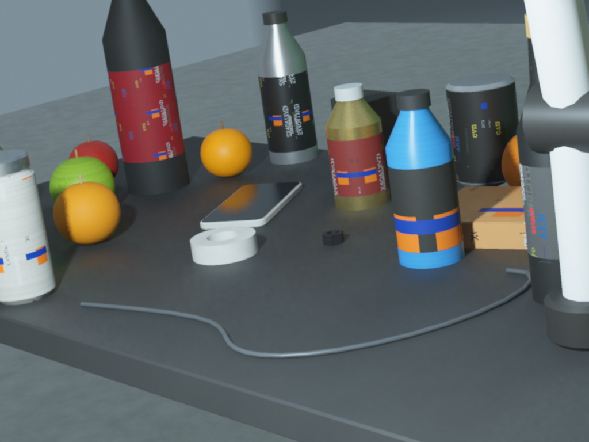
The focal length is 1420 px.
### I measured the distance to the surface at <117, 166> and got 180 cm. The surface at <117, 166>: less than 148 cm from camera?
No

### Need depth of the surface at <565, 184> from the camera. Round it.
104 cm

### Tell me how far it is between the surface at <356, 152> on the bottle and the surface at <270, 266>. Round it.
20 cm

